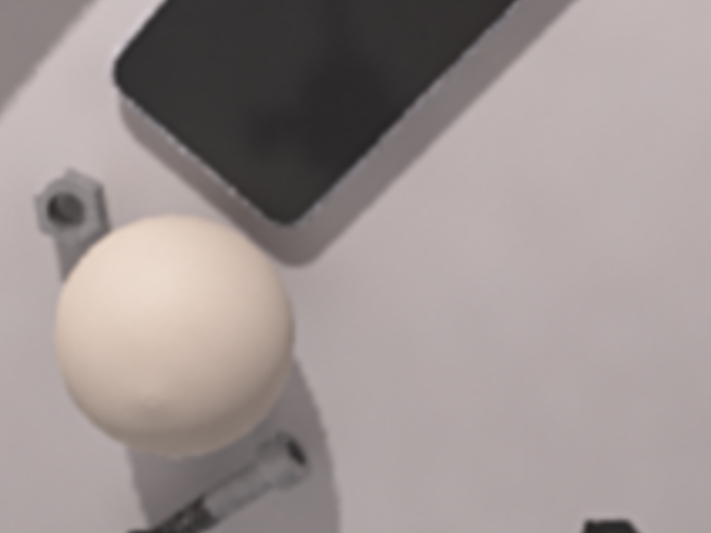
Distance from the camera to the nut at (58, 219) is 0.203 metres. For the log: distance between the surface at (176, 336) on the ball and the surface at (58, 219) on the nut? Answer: Around 0.067 metres
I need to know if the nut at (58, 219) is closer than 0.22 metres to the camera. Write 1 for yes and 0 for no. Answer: 1
